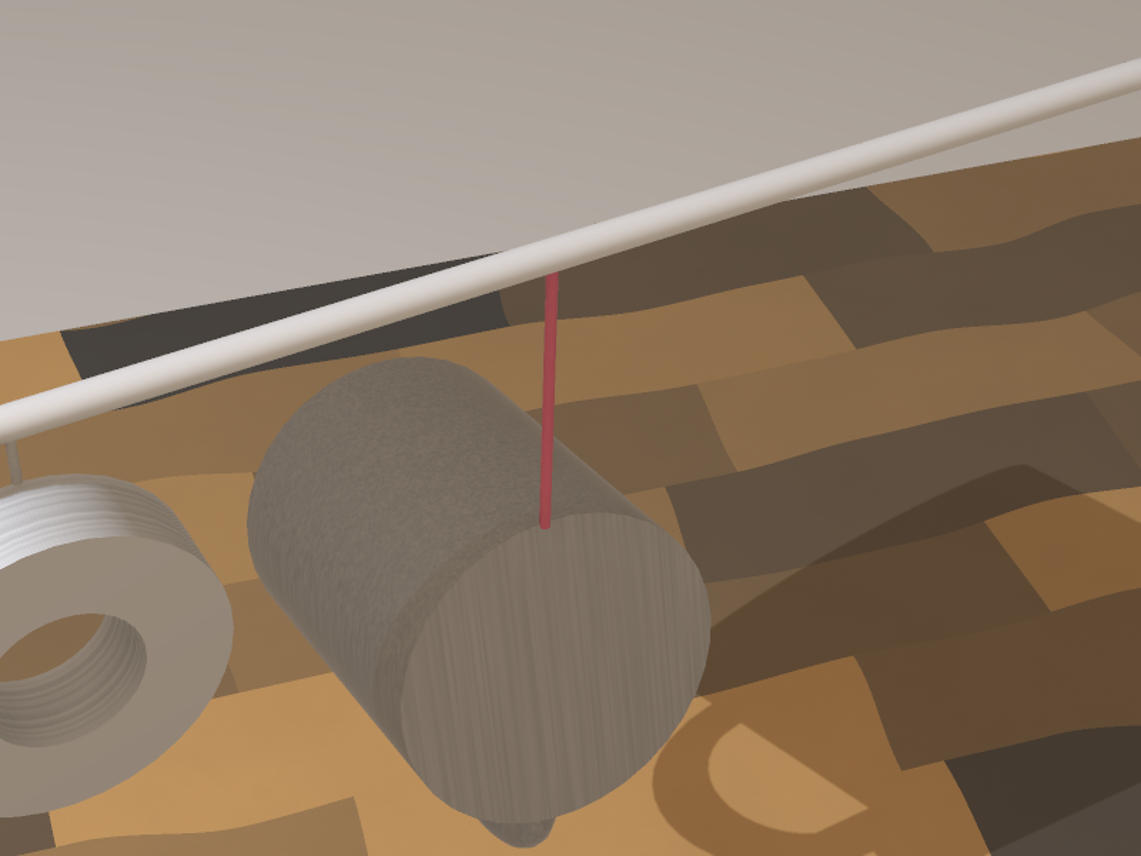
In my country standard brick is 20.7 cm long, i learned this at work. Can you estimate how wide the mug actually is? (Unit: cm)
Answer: 7.5 cm
